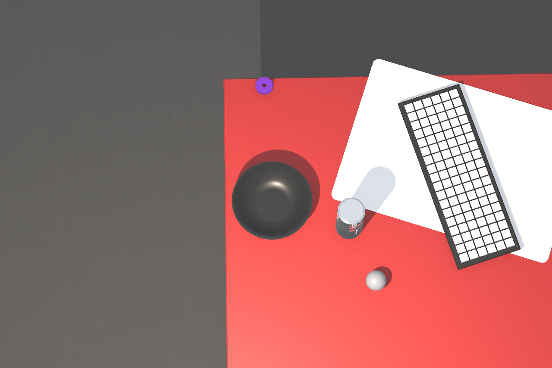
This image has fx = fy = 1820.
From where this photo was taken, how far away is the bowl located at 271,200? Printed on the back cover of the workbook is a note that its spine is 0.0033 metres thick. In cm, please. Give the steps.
True span ≈ 15.8 cm
Edge pixels: (231, 200), (312, 200)
Span in the image = 312 − 231 = 81 px
Distance = focal length × true span ÷ span in the image = 1820 × 15.8 ÷ 81 = 355.0 cm
